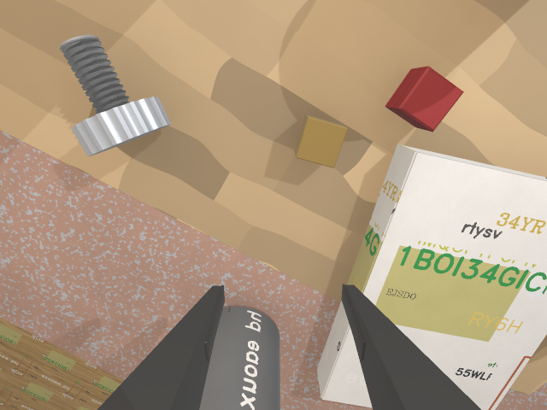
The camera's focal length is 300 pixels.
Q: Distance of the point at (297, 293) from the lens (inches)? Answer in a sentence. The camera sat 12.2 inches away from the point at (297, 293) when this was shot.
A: The stated value is 12.2 inches.
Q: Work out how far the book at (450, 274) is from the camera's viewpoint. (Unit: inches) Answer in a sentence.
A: The depth is 10.1 inches.
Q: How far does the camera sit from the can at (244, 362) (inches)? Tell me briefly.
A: Depth: 9.7 inches.
